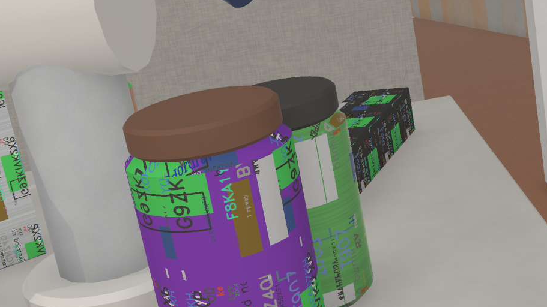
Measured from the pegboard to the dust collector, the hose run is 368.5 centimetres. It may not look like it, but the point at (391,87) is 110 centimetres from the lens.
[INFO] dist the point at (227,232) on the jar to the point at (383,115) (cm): 30.8
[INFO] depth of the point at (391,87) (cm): 110
